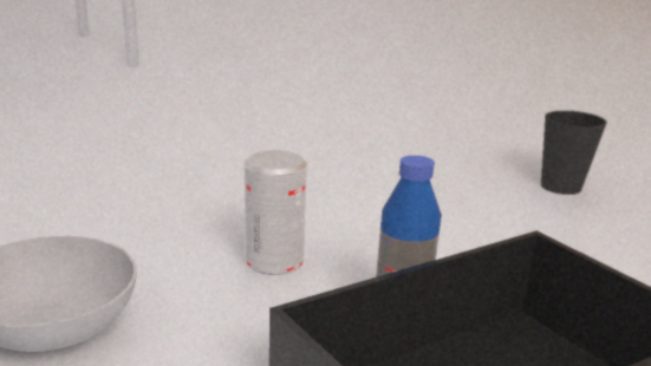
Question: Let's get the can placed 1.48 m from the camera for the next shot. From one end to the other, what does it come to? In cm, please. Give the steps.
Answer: Depth ≈ 77.1 cm
Opposite edges: (275, 150), (275, 274)
Size in the image = 274 − 150 = 124 px
Focal length ≈ 720 px
Real size = depth × size in the image ÷ focal length = 77.1 × 124 ÷ 720 = 13.3 cm
